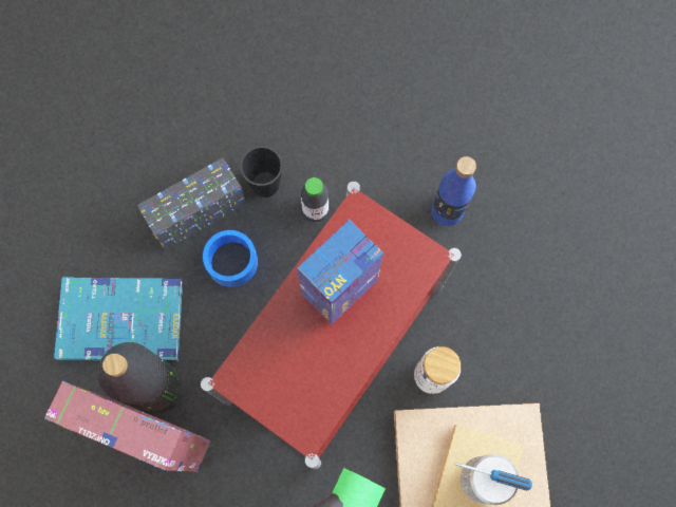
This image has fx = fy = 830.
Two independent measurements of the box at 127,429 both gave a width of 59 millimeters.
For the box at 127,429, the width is 59 millimeters.
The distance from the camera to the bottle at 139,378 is 1194 millimeters.
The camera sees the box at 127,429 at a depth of 1148 millimeters.
